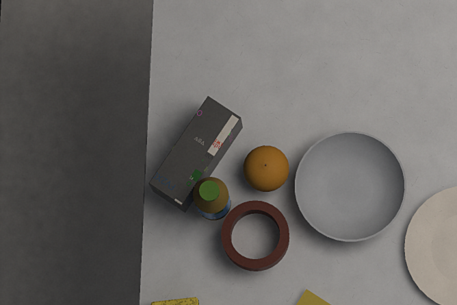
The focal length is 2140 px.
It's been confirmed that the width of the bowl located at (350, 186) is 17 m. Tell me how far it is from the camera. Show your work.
17 m can't be right, so I'll go by the picture.
Real span ≈ 17.0 cm
Endpoints: (295, 186), (406, 186)
Span in pixels = 406 − 295 = 111 px
Distance = focal length × real span / span in pixels = 2140 × 17.0 / 111 = 327.7 cm
